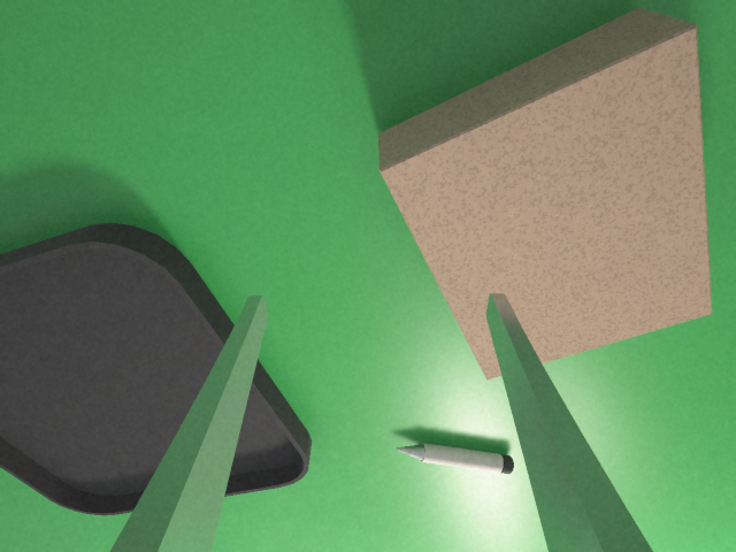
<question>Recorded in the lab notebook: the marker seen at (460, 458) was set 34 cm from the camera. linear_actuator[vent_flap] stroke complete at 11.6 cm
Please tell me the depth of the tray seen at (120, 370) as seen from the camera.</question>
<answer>29.7 cm</answer>
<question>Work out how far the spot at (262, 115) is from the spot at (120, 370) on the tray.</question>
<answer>20.2 cm</answer>
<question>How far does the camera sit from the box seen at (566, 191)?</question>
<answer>17.4 cm</answer>
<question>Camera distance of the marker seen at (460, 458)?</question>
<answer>34 cm</answer>
